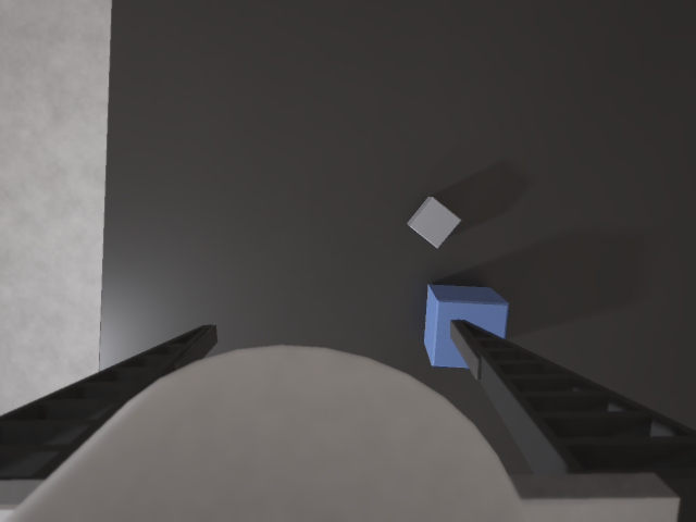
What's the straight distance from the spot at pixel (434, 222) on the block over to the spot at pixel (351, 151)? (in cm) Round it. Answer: 7
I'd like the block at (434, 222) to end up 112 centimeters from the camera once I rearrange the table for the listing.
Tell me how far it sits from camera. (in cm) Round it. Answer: 24
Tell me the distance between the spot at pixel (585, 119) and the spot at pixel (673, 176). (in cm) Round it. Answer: 7
